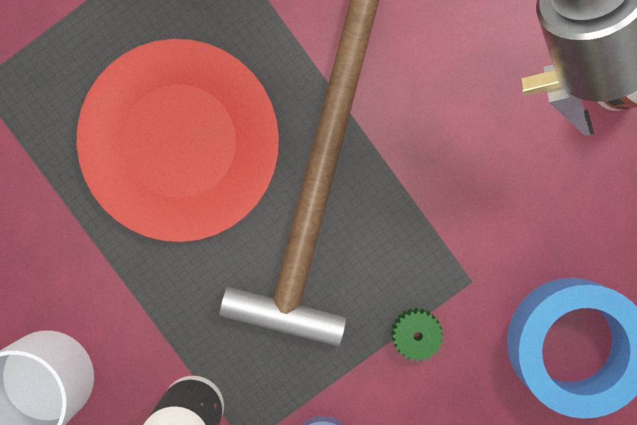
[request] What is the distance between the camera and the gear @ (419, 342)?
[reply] I'd say 79 centimeters.
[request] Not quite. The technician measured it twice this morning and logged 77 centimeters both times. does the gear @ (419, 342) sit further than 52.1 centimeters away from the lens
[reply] Yes.
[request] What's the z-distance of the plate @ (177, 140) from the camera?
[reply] That's 77.7 centimeters.
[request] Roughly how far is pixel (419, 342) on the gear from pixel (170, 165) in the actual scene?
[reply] 26.6 centimeters
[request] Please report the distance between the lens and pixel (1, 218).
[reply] 78.5 centimeters from the camera.
